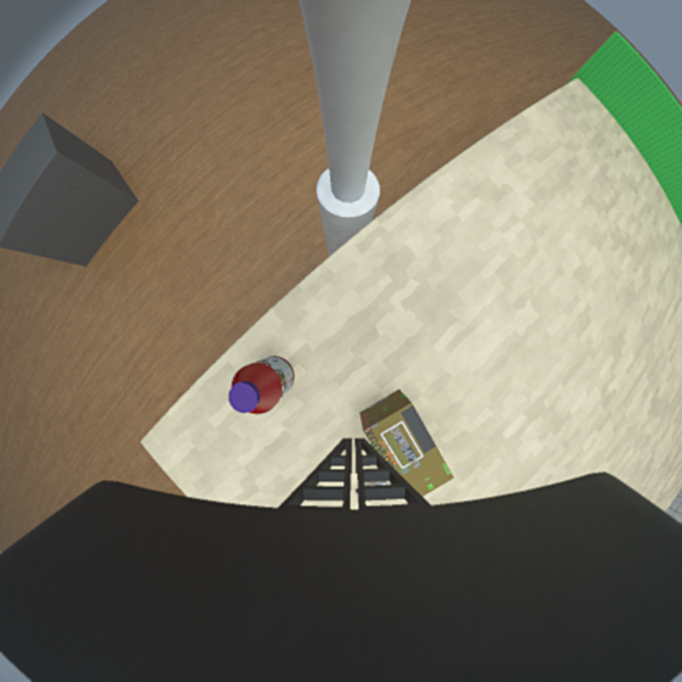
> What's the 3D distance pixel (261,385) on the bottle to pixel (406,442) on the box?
The straight-line distance between pixel (261,385) on the bottle and pixel (406,442) on the box is 181 millimeters.
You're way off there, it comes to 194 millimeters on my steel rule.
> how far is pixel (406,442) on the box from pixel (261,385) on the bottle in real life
The 3D distance between pixel (261,385) on the bottle and pixel (406,442) on the box comes to 194 millimeters.
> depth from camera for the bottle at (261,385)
The range from the camera to the bottle at (261,385) is 329 millimeters.
